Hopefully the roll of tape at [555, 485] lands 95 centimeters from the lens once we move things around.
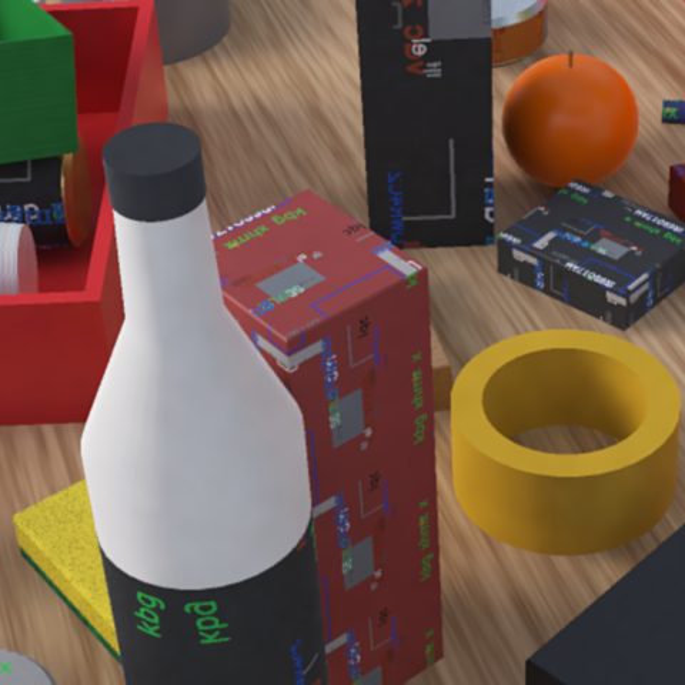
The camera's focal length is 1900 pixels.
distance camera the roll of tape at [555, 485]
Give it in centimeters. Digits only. 82.9
